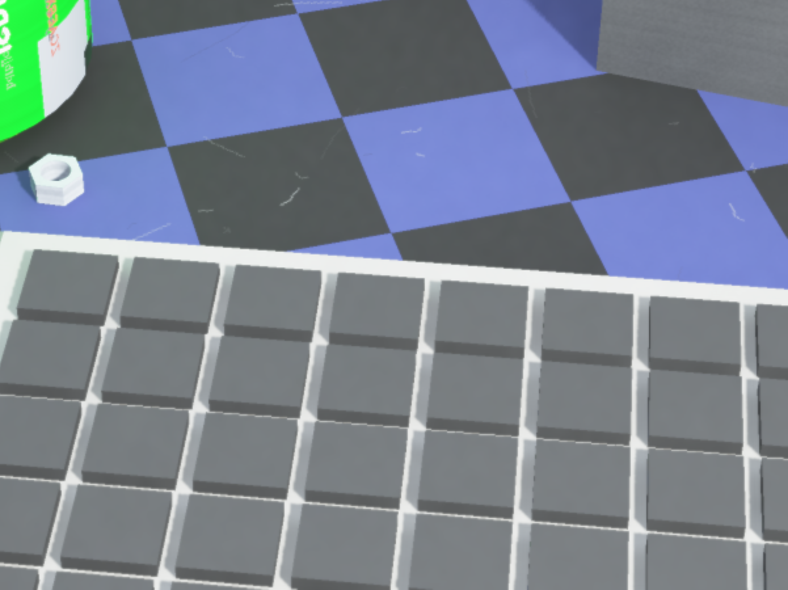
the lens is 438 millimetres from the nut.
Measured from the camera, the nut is 438 millimetres away.
